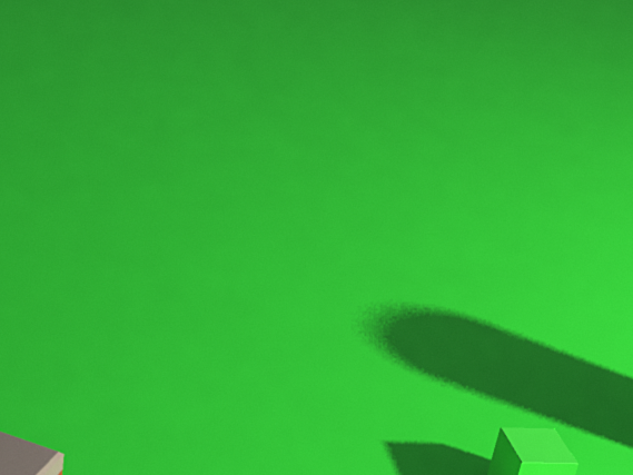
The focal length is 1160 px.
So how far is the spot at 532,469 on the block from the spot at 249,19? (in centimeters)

Estimated: 91.6 centimetres.

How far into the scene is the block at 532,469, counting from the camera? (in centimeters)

56.5 centimetres from the camera.

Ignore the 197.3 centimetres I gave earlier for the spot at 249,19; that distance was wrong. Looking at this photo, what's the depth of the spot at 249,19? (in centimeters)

The depth is 138.3 centimetres.

